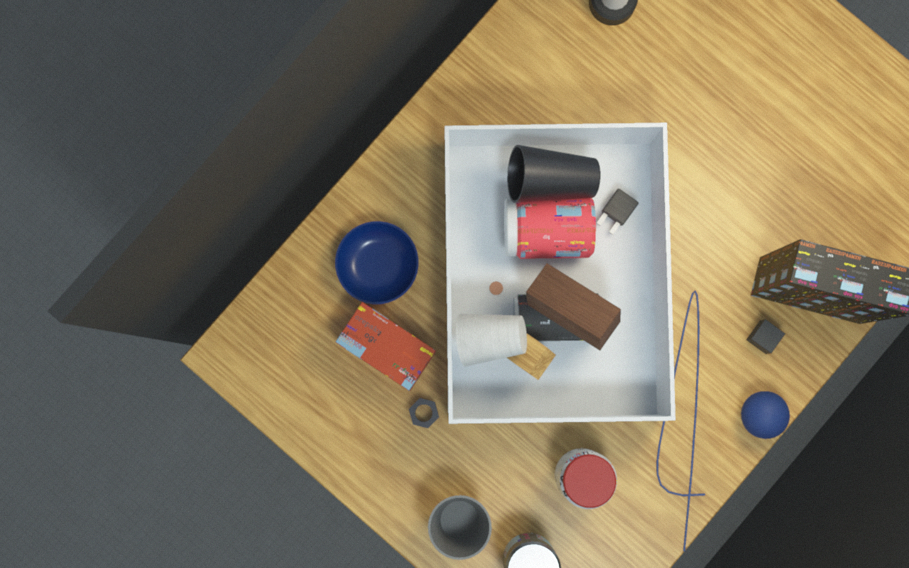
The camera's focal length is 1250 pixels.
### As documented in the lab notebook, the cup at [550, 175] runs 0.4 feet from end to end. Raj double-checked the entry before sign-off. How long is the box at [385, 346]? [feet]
0.4

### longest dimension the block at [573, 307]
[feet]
0.4

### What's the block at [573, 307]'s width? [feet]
0.2

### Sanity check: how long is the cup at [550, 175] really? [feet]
0.4

